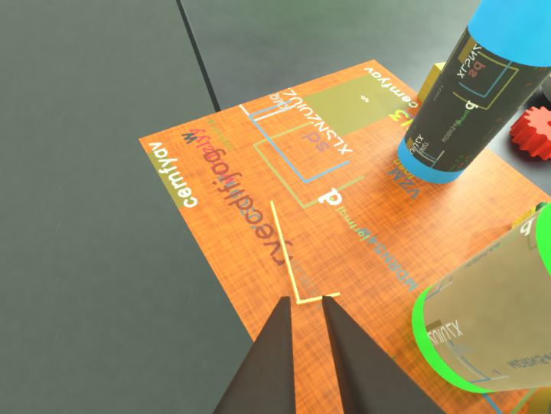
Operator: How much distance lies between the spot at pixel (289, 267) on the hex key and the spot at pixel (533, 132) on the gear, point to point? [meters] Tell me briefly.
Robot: I get 0.262 meters.
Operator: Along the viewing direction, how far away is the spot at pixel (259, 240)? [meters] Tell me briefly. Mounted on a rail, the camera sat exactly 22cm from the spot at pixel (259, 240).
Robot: Depth: 0.22 meters.
